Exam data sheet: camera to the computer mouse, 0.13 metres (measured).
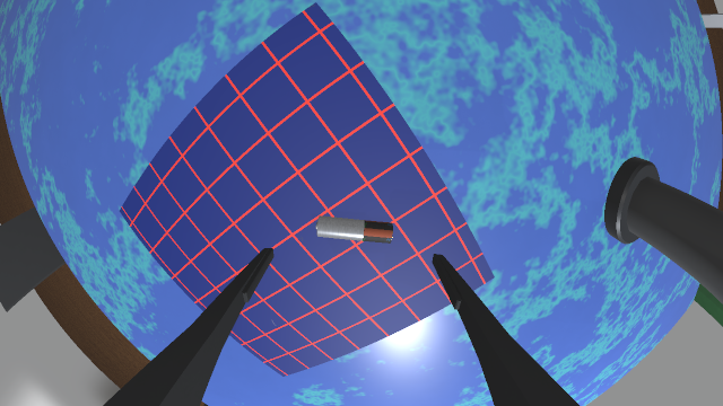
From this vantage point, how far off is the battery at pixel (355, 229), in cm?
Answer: Roughly 17.3 centimeters
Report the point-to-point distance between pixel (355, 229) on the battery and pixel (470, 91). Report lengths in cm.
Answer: Roughly 12 centimeters
